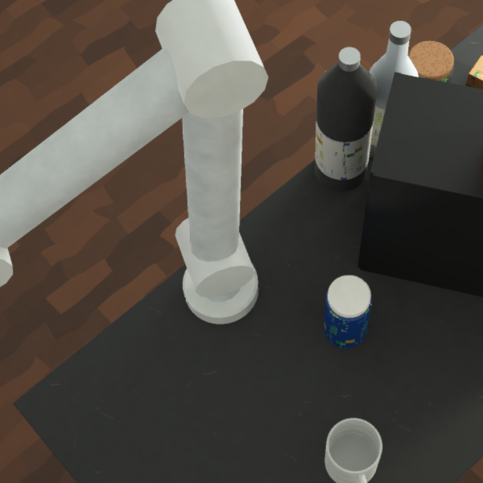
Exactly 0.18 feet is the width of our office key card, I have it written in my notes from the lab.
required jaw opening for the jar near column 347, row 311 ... 0.2 feet
